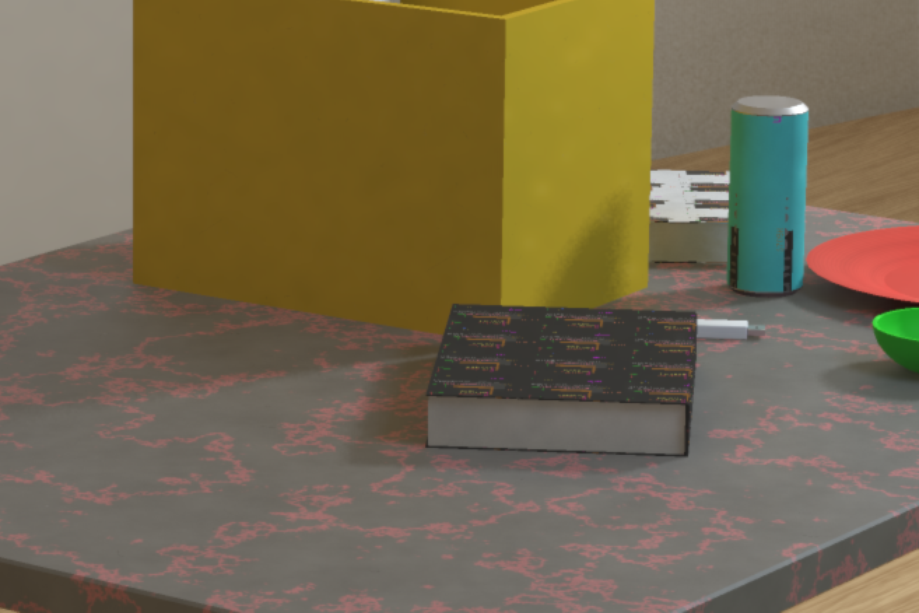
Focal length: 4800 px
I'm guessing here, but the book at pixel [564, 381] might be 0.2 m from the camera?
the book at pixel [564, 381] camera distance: 3 m.
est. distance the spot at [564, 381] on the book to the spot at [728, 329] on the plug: 0.3 m.
